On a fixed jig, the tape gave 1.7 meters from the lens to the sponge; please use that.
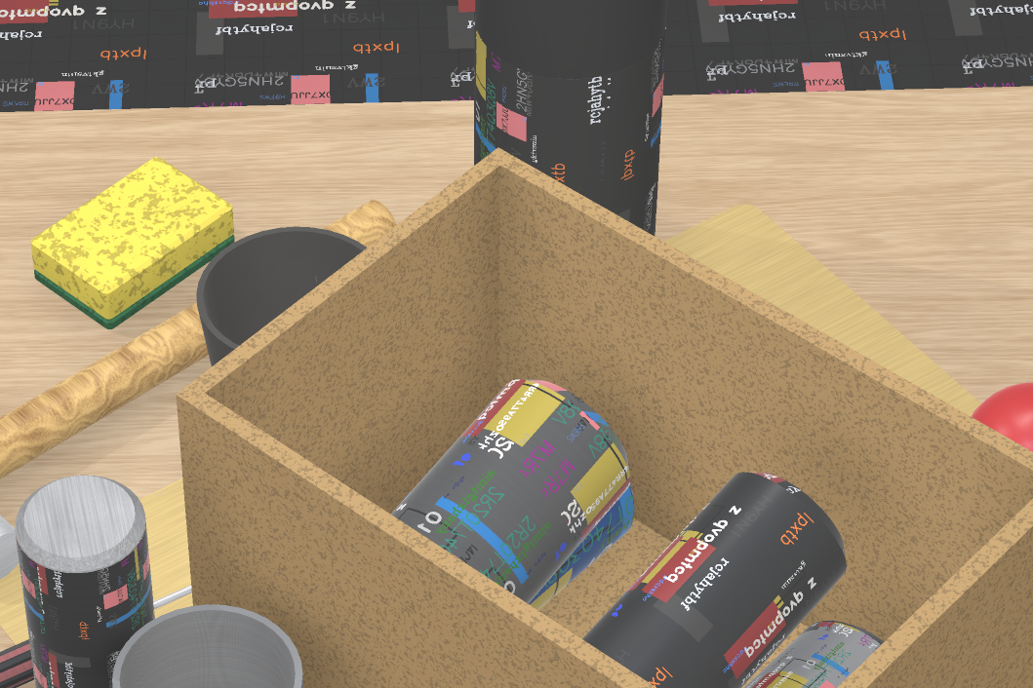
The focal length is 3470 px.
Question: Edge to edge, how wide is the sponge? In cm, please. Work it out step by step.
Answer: Distance = 170.0 cm, as given
Edges: (99, 193), (167, 289)
Span in the image = sqrt((167 - 99)^2 + (289 - 193)^2) = 118 px
Physical span = distance * span in the image / focal length = 170.0 * 118 / 3470 = 5.8 cm
